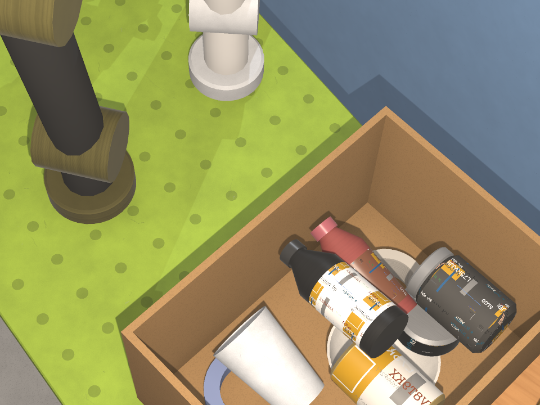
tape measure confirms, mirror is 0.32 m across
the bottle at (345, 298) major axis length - 0.16 m
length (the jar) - 0.12 m
